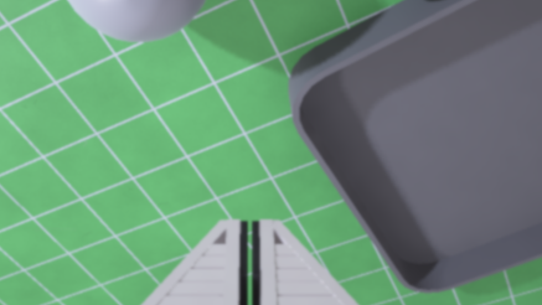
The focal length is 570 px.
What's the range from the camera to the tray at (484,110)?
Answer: Around 0.289 m.
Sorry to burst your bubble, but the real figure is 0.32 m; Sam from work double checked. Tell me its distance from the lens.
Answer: Based on your figure, 0.32 m.
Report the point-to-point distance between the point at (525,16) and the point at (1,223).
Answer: I get 0.328 m.
